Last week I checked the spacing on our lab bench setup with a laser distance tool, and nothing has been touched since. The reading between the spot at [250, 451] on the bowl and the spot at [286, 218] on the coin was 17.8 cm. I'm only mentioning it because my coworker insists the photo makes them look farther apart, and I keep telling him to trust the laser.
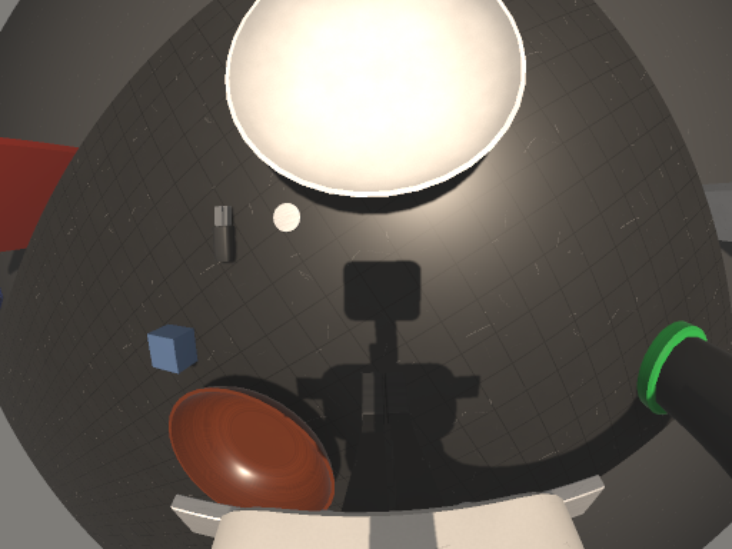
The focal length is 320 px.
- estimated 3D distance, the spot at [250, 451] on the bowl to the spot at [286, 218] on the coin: 17.8 cm
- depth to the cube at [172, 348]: 18.4 cm
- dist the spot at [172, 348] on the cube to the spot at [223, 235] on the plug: 8.3 cm
